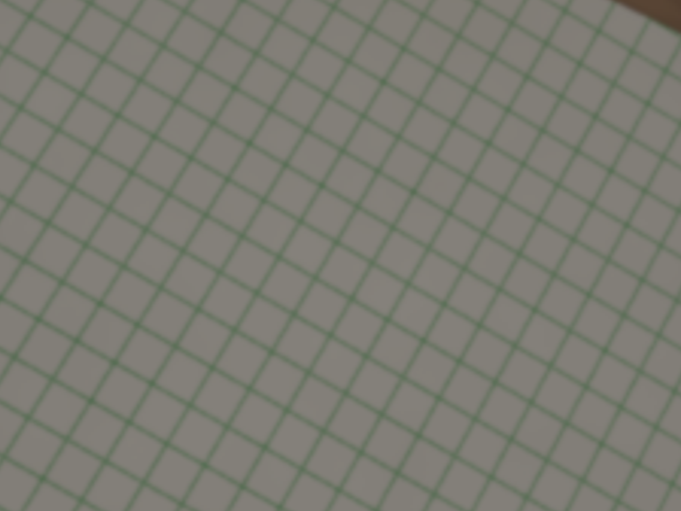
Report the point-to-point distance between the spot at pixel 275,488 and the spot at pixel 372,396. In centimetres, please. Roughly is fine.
4 cm
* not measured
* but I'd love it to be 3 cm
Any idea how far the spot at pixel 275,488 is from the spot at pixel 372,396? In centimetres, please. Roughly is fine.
4 cm
